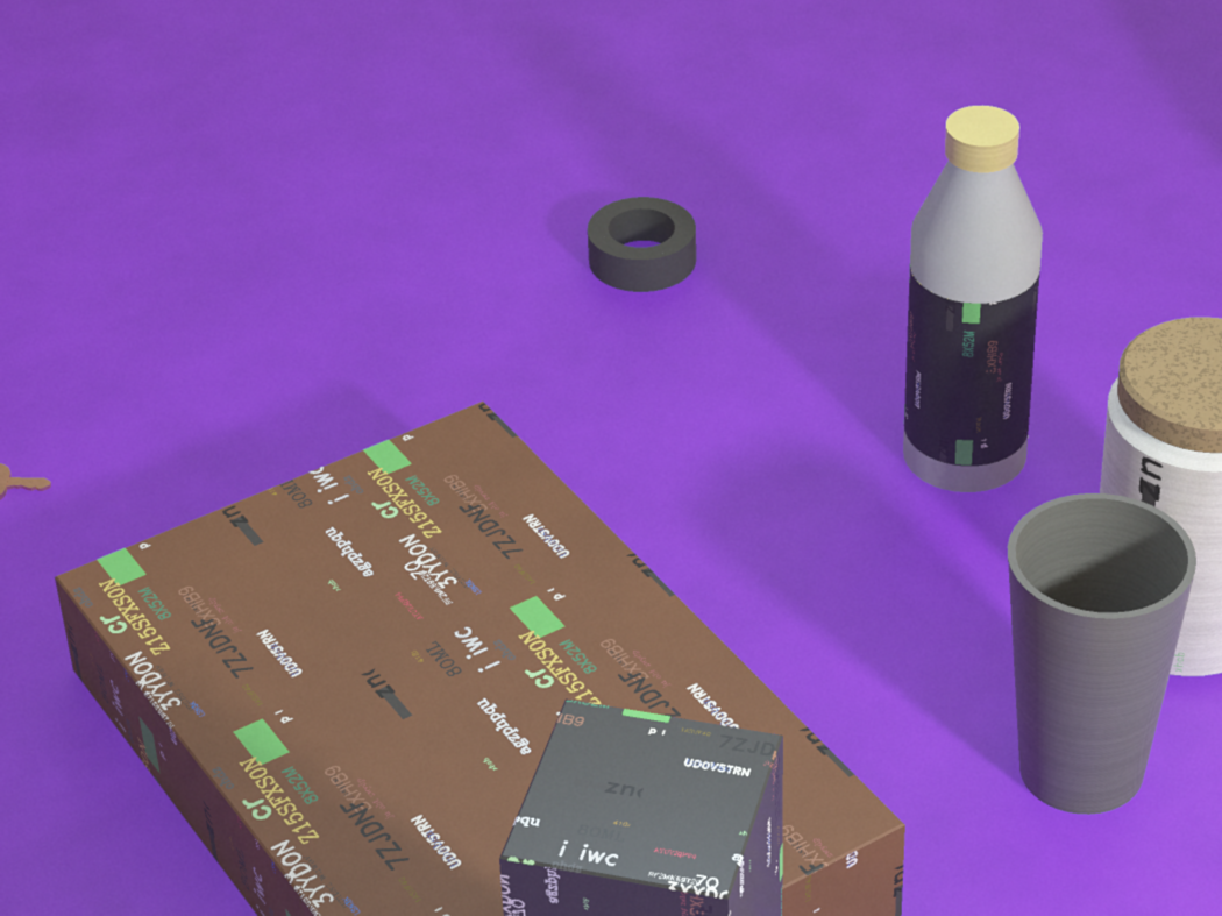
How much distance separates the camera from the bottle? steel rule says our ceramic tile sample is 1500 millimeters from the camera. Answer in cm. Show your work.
Actual size ≈ 5.4 cm
Opposite edges: (909, 295), (1036, 302)
Apparent size = sqrt((1036 - 909)^2 + (302 - 295)^2) = 127 px
Focal length ≈ 3040 px
Distance from the camera = focal length * actual size / apparent size = 3040 * 5.4 / 127 = 129.3 cm
